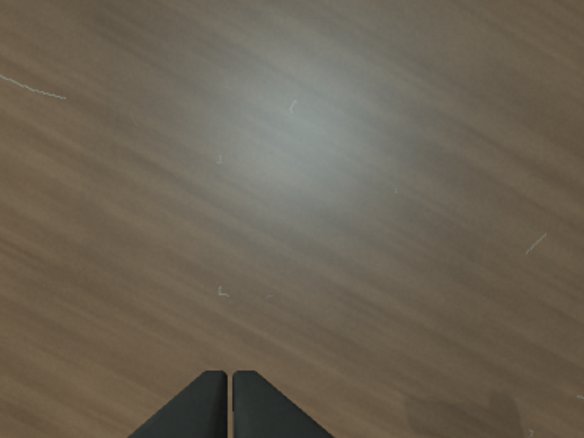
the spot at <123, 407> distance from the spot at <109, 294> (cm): 3.9
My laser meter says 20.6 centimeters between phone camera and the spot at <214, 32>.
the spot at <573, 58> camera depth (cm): 21.4
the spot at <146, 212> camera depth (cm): 21.7
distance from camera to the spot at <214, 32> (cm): 20.6
